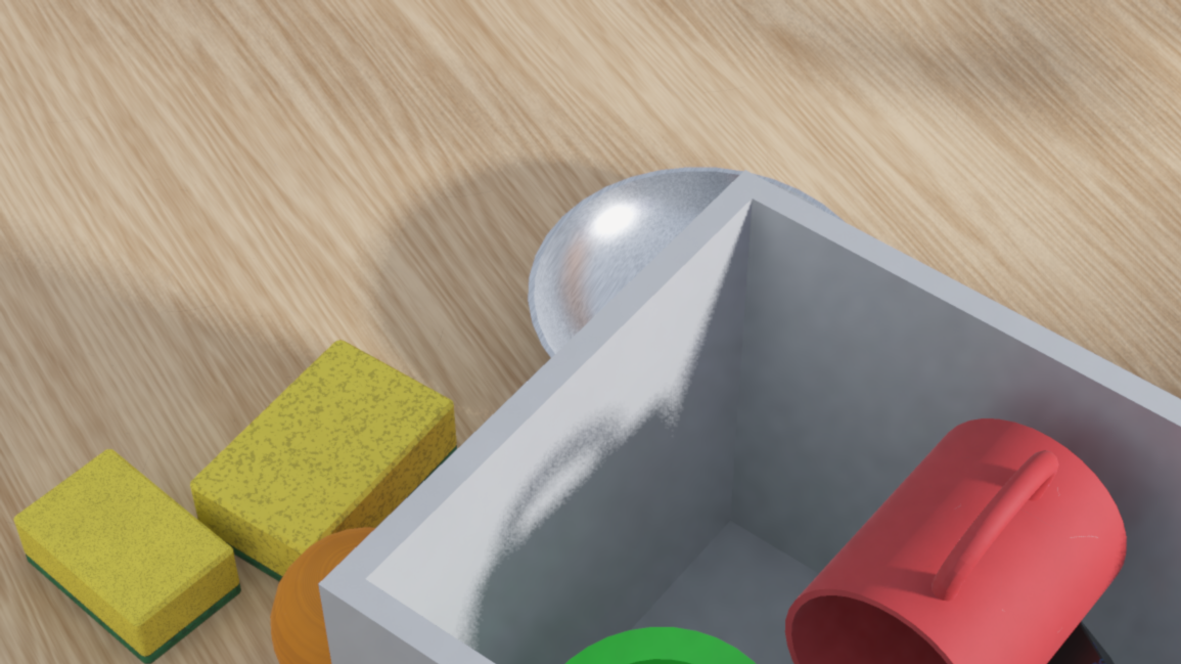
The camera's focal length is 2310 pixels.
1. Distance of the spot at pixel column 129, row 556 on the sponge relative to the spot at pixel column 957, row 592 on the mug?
413 mm
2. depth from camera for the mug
821 mm
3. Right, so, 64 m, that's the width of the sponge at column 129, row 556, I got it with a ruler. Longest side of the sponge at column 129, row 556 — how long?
94 mm
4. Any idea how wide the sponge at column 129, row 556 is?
About 64 mm, going by the photo. Is 64 m a typo?
